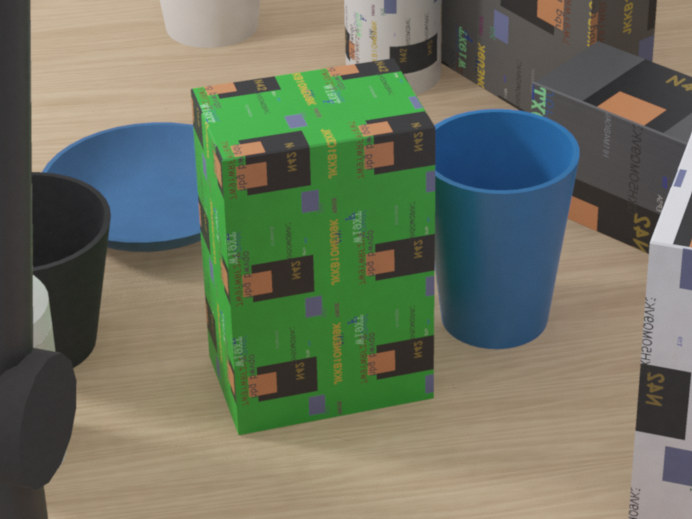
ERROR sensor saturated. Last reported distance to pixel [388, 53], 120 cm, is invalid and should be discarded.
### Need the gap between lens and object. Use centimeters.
The camera is separated from pixel [388, 53] by 127.3 cm.

